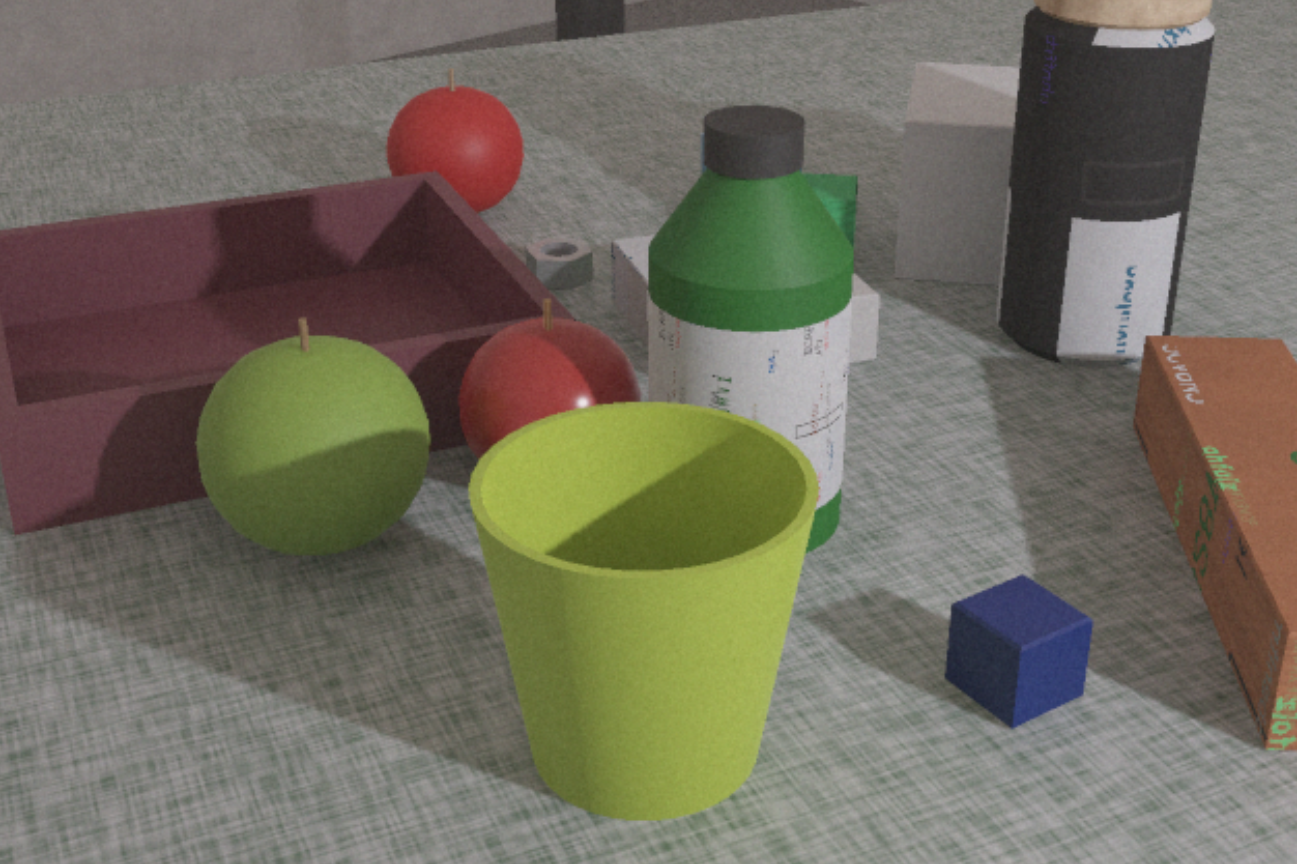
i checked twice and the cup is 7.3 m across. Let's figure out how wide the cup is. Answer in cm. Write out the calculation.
7.3 m can't be right, so I'll go by the picture.
Distance ≈ 39.6 cm
Endpoints: (506, 642), (800, 571)
Size in pixels = √((800 - 506)² + (642 - 571)²) = 302 px
Focal length ≈ 1660 px
Real size = distance · size in pixels / focal length = 39.6 · 302 / 1660 = 7.2 cm
